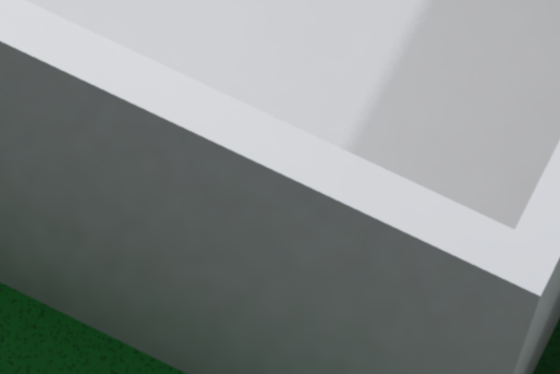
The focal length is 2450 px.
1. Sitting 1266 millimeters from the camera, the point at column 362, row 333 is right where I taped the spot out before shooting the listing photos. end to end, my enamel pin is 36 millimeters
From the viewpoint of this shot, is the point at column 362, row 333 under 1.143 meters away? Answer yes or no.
No
